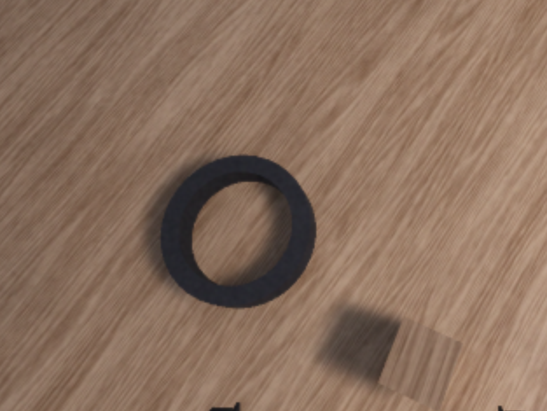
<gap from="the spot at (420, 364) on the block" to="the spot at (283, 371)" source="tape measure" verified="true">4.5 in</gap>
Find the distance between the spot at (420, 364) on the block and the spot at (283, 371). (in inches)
4.5
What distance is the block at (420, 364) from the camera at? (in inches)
13.5
